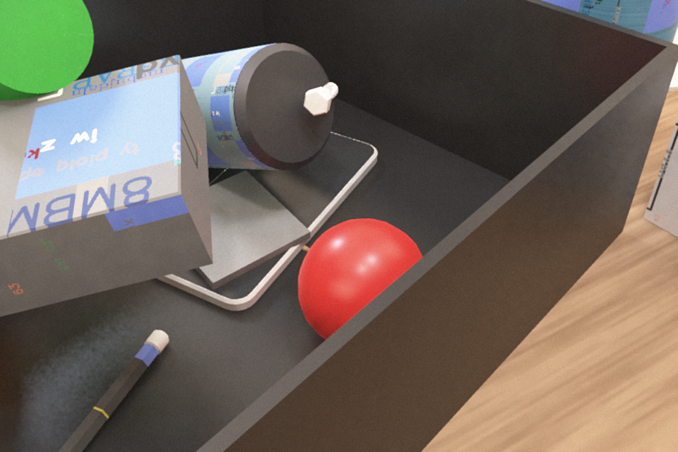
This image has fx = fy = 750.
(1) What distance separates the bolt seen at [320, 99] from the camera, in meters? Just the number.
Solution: 0.381
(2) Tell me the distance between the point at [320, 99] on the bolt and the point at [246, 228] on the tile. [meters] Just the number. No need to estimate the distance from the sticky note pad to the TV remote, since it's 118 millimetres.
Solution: 0.087
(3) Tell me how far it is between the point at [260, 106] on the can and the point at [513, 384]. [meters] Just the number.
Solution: 0.185
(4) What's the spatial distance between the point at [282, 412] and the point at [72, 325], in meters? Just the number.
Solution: 0.21
